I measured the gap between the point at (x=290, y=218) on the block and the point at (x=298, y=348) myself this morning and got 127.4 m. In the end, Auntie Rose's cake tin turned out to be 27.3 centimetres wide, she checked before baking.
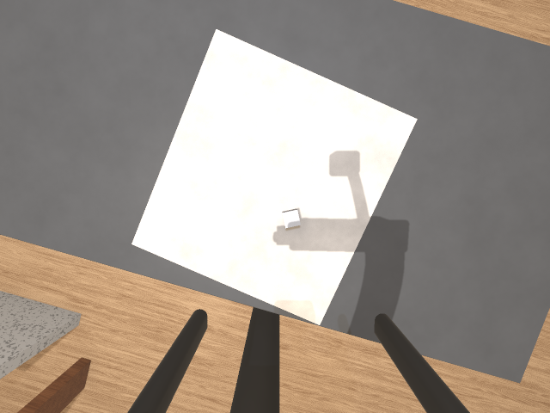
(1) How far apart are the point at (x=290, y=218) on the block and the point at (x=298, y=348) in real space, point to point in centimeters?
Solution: About 127.4 centimetres, going by the photo. Is 127.4 m a typo?
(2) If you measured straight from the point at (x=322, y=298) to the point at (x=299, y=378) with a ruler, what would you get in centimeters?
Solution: 128.8 centimetres
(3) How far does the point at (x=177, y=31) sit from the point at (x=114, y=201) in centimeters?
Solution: 27.4 centimetres
